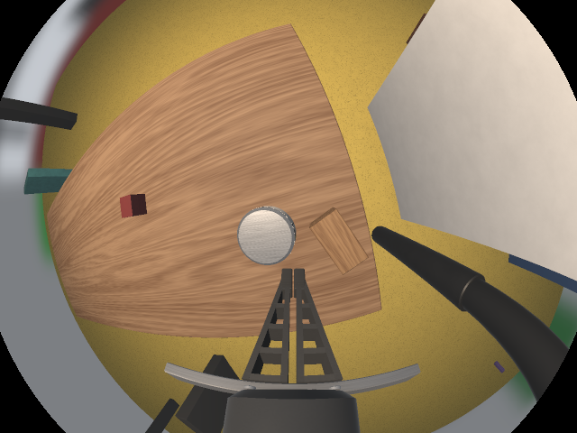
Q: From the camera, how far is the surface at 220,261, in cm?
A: 31.8
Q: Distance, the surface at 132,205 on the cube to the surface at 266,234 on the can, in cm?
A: 27.4
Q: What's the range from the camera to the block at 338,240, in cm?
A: 24.6
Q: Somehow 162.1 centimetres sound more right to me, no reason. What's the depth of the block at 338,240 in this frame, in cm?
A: 24.6
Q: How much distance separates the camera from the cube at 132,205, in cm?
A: 28.8
